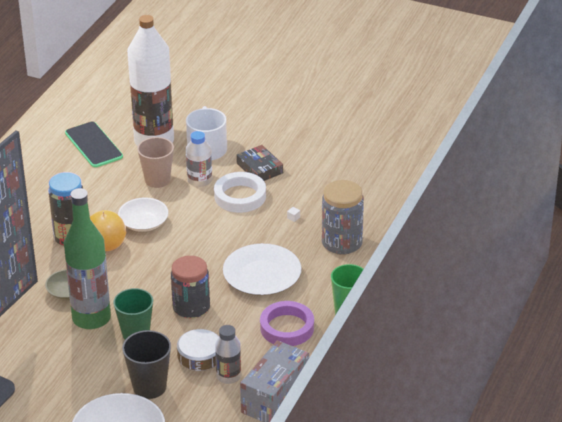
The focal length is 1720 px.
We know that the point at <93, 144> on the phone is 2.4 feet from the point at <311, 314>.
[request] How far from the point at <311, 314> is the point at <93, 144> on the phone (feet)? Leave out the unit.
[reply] 2.4
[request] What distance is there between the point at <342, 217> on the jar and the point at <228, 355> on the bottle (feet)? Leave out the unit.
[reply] 1.4
